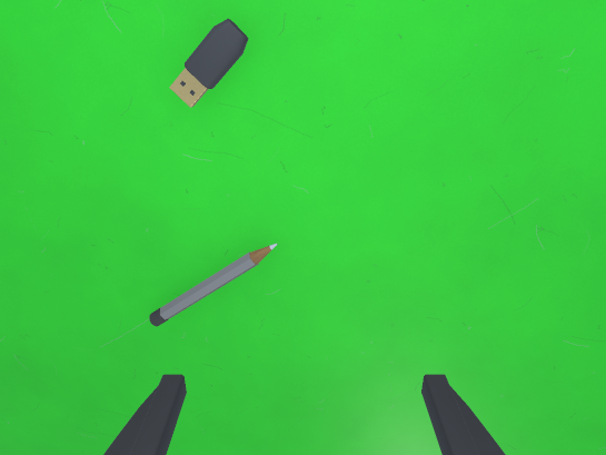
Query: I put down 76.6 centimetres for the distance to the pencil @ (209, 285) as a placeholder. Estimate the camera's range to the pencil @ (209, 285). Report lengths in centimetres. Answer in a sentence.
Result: It's roughly 21.2 centimeters from the lens.
